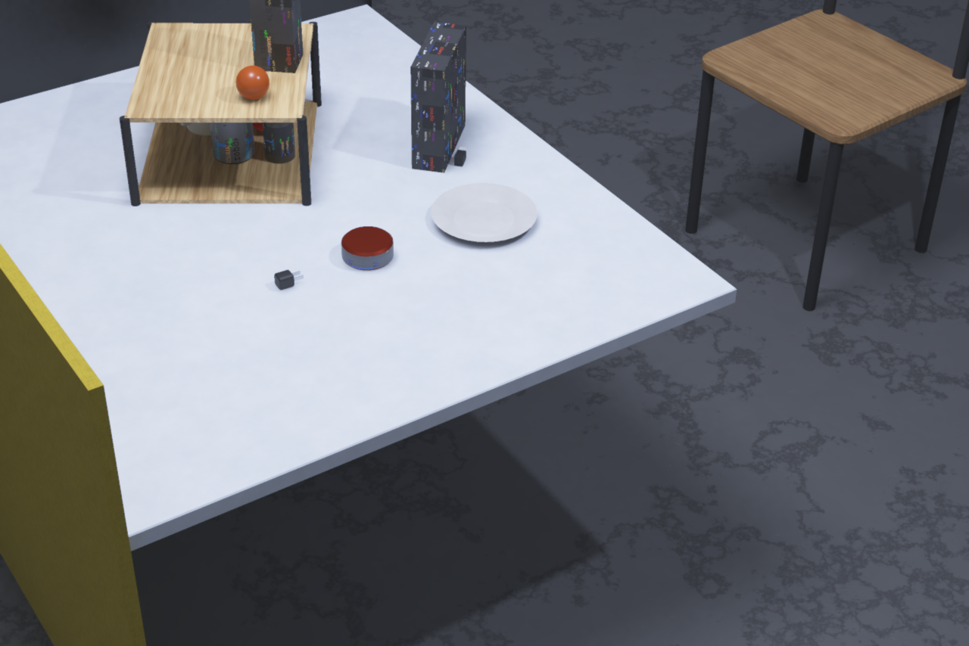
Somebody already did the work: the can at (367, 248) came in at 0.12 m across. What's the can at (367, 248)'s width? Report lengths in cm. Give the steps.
True size = 12.0 cm (given)
Answer: 12.0 cm
